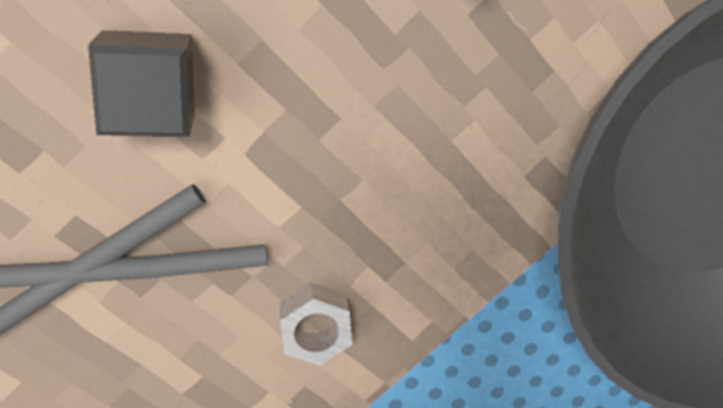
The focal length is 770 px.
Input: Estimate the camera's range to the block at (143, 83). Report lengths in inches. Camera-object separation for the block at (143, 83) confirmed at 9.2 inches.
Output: 9.2 inches
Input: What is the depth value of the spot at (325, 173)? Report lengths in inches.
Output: 11.1 inches
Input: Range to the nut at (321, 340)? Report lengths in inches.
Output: 11.9 inches
